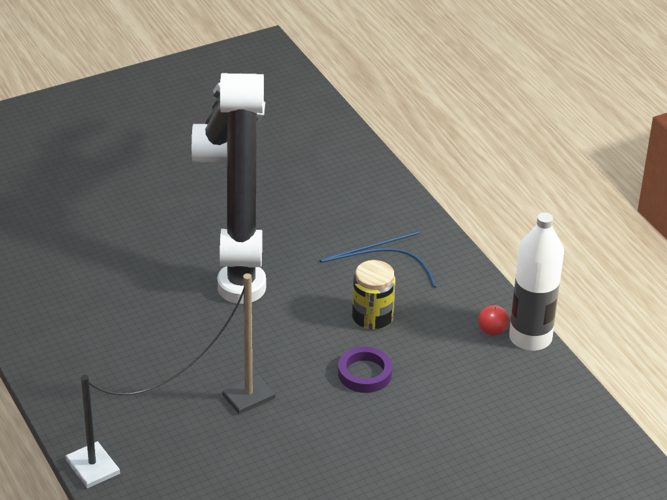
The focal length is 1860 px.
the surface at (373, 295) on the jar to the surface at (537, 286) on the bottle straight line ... 0.33m
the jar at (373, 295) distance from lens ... 3.72m
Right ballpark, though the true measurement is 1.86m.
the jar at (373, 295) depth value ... 1.86m
